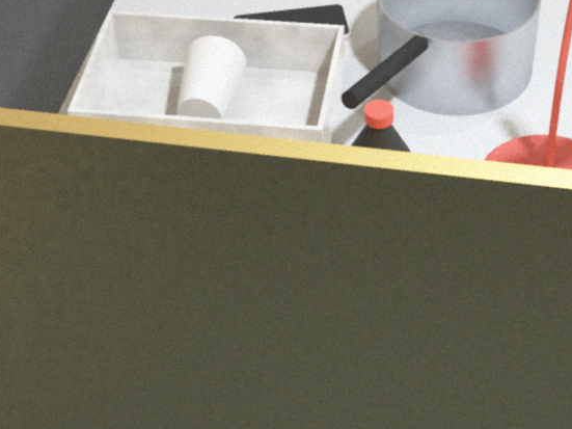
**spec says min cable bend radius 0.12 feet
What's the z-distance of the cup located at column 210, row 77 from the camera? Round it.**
6 feet

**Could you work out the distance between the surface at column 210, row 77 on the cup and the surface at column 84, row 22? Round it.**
5 feet

